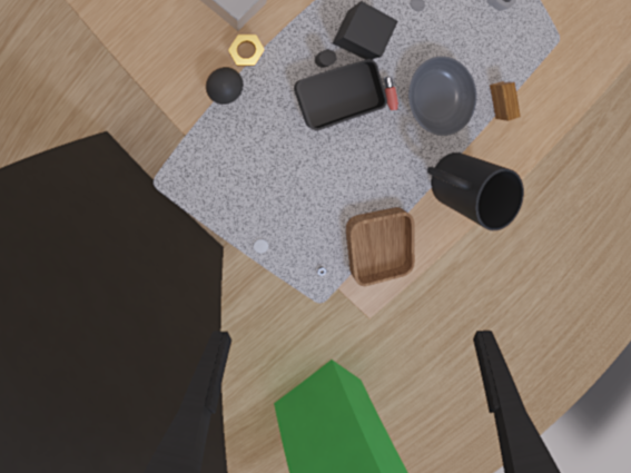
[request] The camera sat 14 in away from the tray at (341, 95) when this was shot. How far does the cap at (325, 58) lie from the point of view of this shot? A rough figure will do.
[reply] Approximately 12 in
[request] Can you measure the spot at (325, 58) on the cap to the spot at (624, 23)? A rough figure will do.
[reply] Approximately 25 in
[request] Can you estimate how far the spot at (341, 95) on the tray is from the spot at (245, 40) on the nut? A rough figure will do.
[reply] Approximately 5 in
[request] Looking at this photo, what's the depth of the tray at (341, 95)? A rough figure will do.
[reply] 14 in
